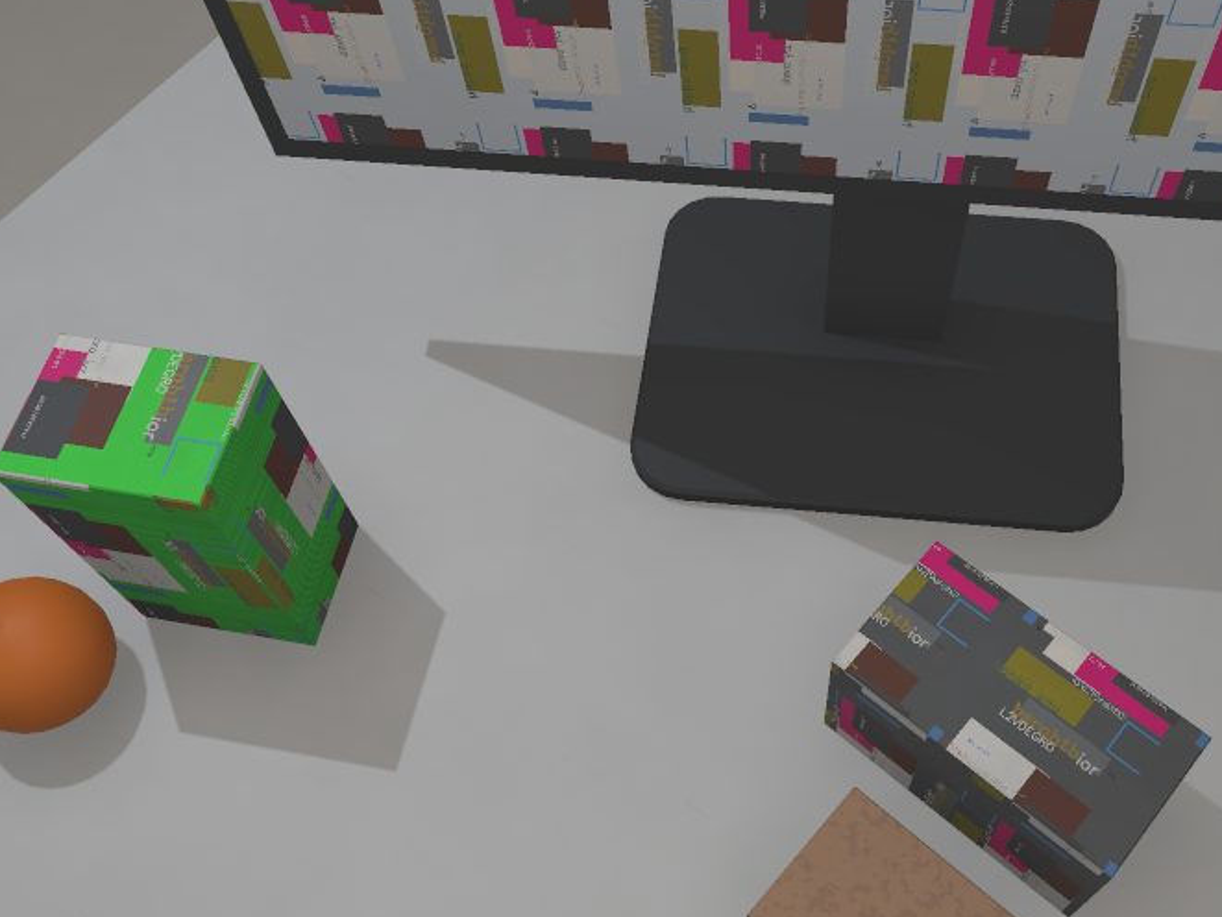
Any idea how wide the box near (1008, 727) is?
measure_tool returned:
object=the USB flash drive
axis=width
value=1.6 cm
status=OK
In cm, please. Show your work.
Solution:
Depth ≈ 46.0 cm
Edge pixels: (862, 625), (1145, 831)
Size in the image = √((1145 − 862)² + (831 − 625)²) = 350 px
Focal length ≈ 1310 px
Real size = depth × size in the image ÷ focal length = 46.0 × 350 ÷ 1310 = 12.3 cm
